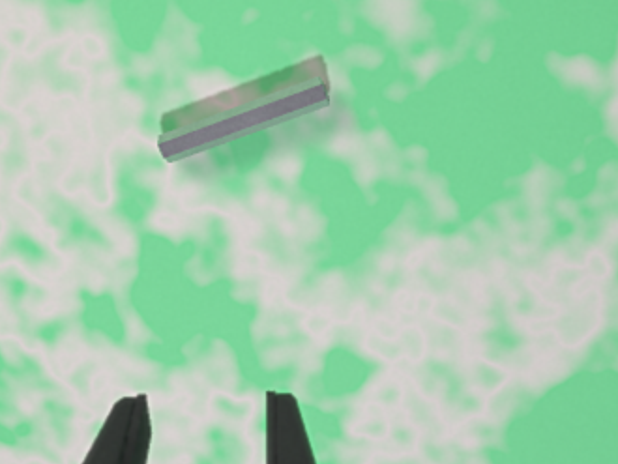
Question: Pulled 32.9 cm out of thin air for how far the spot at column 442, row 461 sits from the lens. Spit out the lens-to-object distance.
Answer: 20.6 cm.

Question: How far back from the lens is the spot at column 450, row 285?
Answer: 19.3 cm.

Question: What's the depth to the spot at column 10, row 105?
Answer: 18.8 cm.

